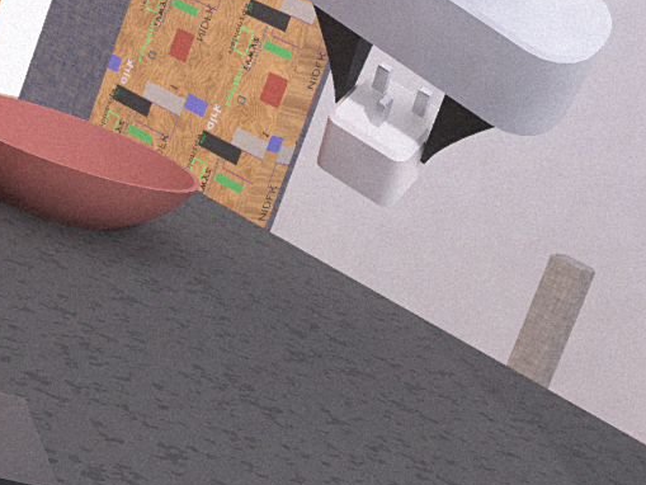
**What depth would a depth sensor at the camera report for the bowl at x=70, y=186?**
~73.8 cm

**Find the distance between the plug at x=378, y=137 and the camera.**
~78 cm

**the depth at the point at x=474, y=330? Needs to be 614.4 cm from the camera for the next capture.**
~430.1 cm

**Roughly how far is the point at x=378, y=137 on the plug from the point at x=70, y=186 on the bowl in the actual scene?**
~14.1 cm

